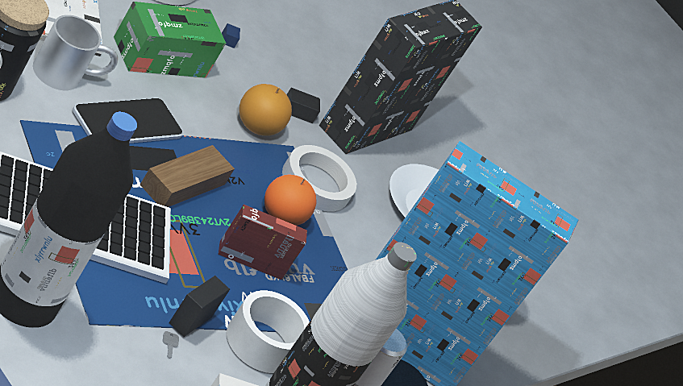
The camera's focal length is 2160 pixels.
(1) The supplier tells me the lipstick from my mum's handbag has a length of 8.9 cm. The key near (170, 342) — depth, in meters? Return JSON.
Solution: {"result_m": 2.66}
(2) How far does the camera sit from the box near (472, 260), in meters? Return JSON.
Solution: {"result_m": 2.72}
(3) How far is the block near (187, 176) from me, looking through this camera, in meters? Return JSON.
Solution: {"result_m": 2.85}
